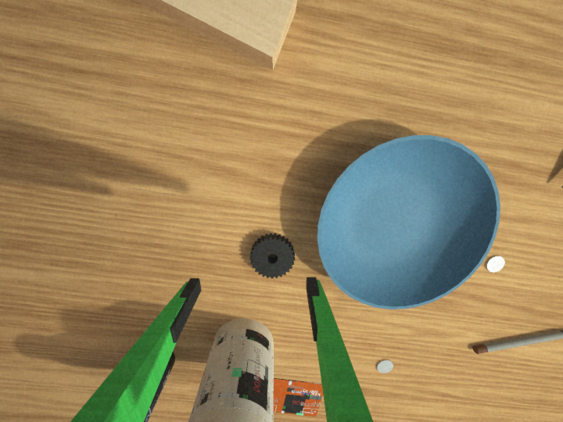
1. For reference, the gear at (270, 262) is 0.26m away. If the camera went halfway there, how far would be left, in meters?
0.13m
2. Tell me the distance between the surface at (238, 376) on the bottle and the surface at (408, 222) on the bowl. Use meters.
0.239m
